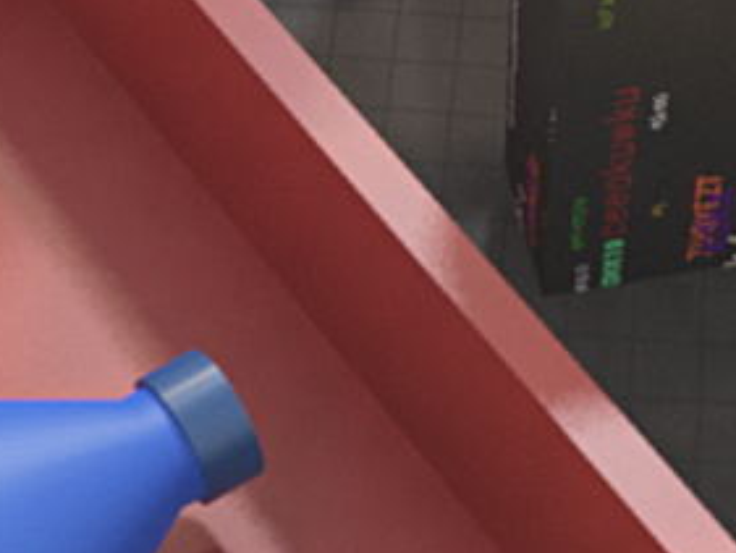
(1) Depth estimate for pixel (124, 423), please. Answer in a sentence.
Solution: It's about 540 mm away.
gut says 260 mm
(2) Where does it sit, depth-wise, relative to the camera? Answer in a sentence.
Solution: The depth is 540 mm.
